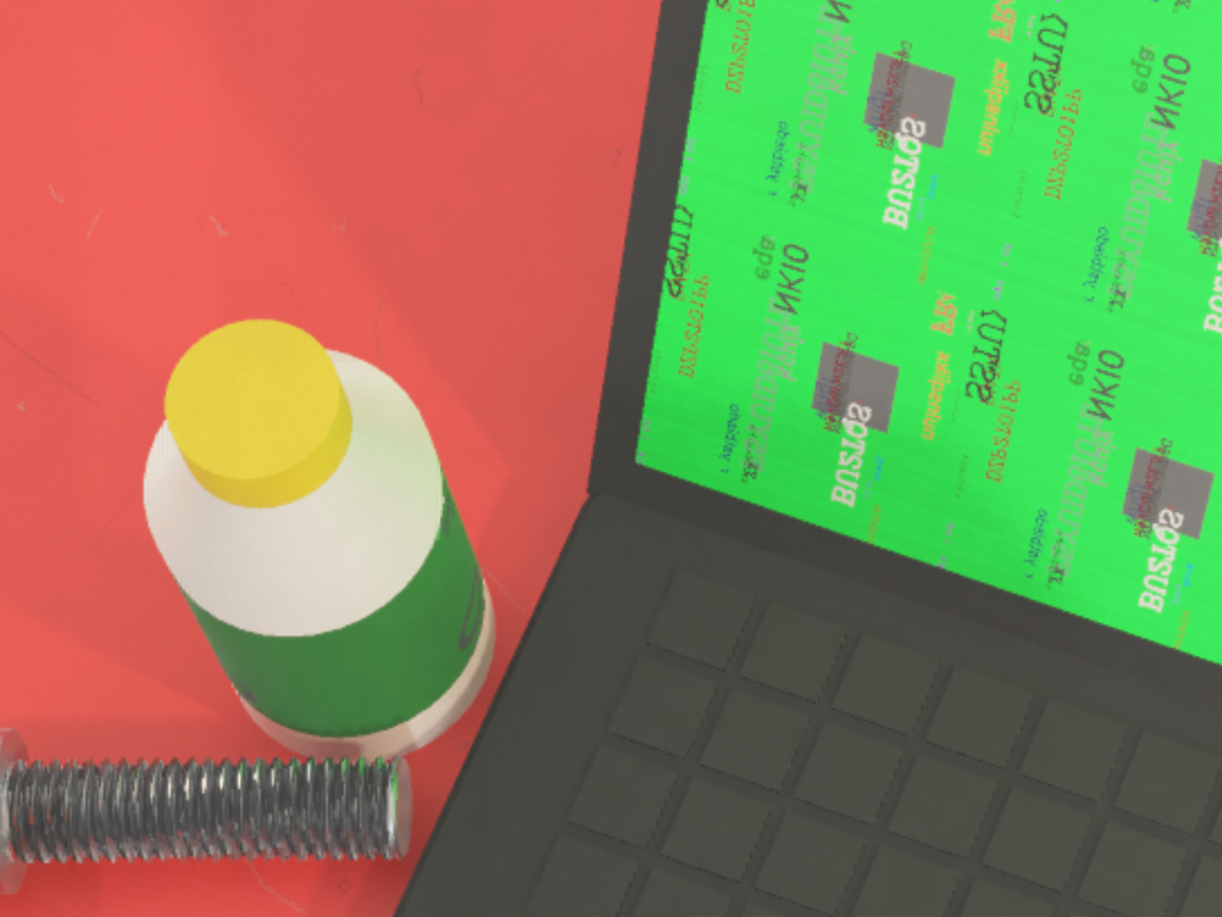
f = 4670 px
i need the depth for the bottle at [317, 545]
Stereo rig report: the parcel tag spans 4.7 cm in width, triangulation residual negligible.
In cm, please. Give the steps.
True span ≈ 5.0 cm
Endpoints: (186, 595), (448, 483)
Span in pixels = √((448 − 186)² + (595 − 483)²) = 285 px
Distance = focal length × true span / span in pixels = 4670 × 5.0 / 285 = 81.9 cm
